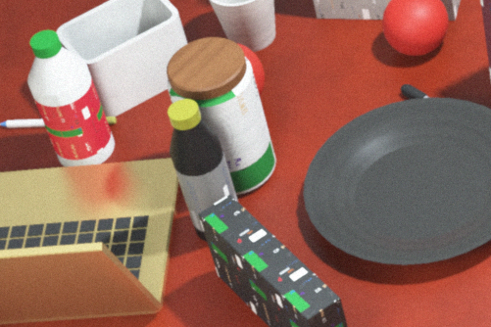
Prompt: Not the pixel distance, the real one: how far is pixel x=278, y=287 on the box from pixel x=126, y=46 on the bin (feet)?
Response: 1.4 feet

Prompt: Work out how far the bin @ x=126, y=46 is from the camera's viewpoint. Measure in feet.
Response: 6.2 feet

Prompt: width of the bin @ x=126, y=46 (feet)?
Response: 0.4 feet

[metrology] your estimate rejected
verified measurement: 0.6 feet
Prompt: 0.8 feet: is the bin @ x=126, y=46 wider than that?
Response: no

